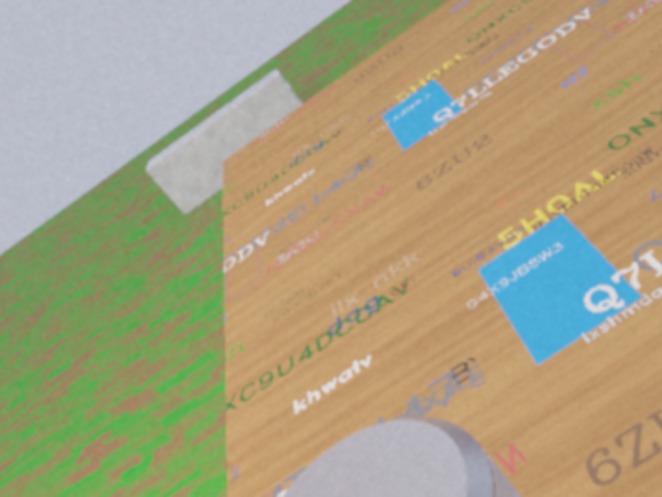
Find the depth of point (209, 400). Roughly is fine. ~80 inches
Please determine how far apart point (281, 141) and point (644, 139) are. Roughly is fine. ~18 inches
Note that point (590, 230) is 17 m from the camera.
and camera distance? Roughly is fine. 17 m can't be right. It looks like about 17 inches.
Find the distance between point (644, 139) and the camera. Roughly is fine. ~18 inches
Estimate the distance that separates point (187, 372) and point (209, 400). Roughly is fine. ~8 inches
